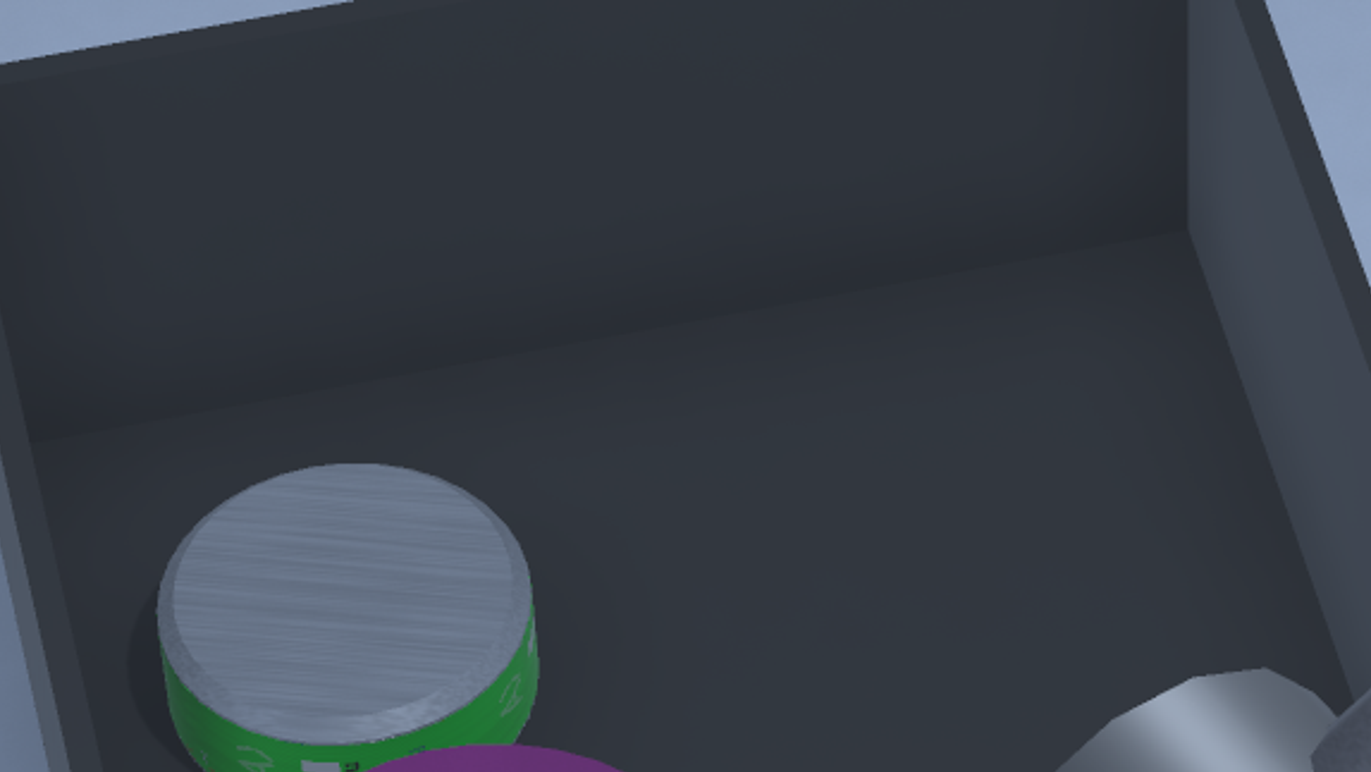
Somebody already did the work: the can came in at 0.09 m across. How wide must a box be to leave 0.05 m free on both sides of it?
That comes to 0.19 m.
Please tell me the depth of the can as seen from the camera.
It's 2 m away.
